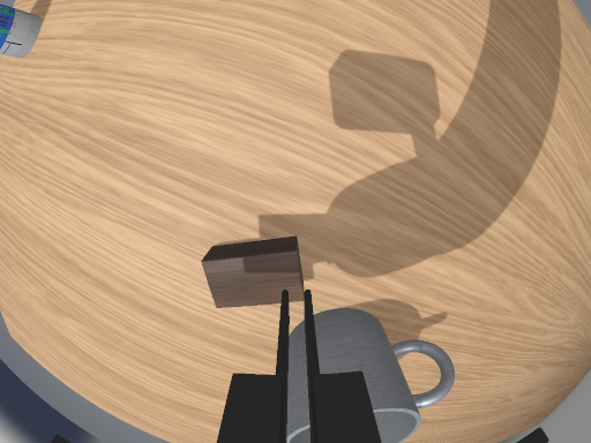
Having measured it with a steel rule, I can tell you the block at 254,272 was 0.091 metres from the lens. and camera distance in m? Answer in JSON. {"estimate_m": 0.091}
